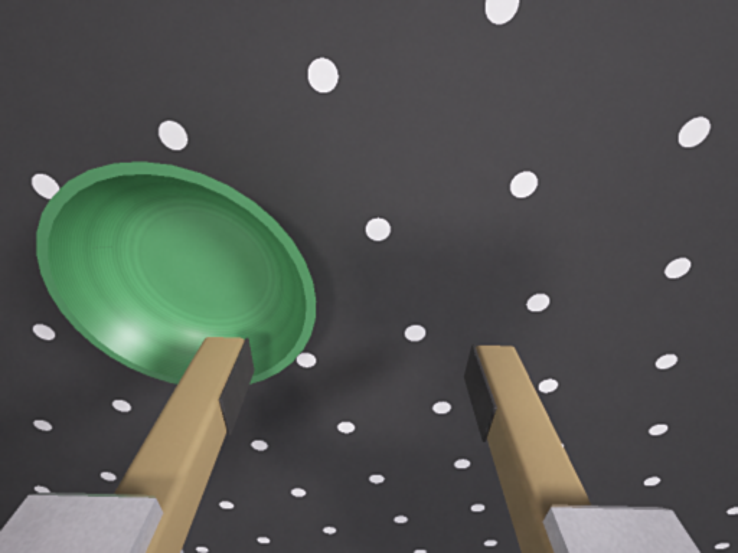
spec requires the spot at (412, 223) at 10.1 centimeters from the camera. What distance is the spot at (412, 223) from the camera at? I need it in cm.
About 11.9 centimeters.
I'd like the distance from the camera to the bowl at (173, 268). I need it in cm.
Close to 12.4 centimeters.
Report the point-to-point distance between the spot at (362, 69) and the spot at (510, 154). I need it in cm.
Roughly 4.9 centimeters in a straight line.
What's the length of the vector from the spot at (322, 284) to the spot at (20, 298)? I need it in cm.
11.5 centimeters or so.
